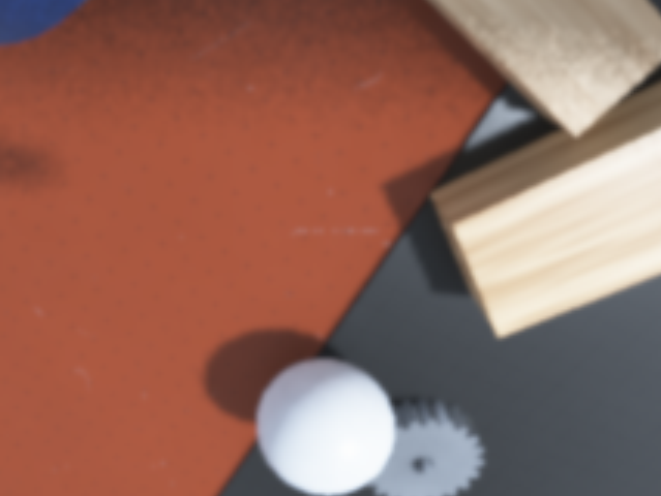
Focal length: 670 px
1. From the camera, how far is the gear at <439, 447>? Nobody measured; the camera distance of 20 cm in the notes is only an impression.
31.9 cm.
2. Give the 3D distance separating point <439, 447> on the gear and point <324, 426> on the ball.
8.1 cm.
